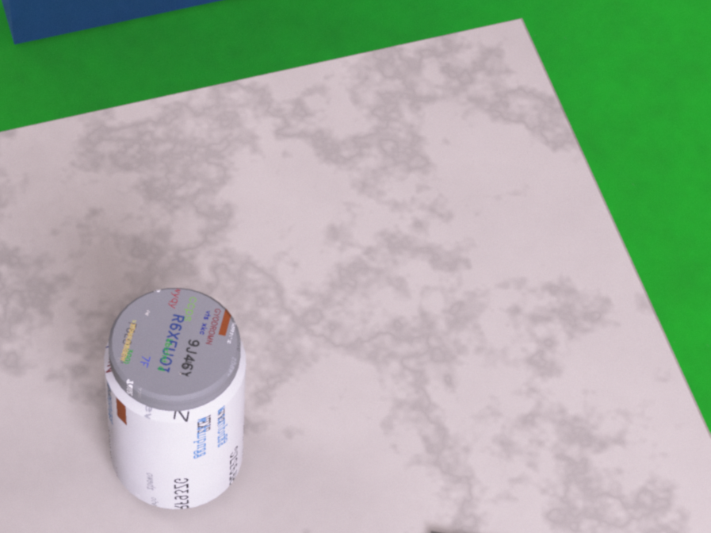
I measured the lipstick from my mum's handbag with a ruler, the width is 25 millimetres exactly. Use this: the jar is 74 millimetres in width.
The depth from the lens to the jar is 1140 millimetres.
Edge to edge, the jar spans 74 millimetres.
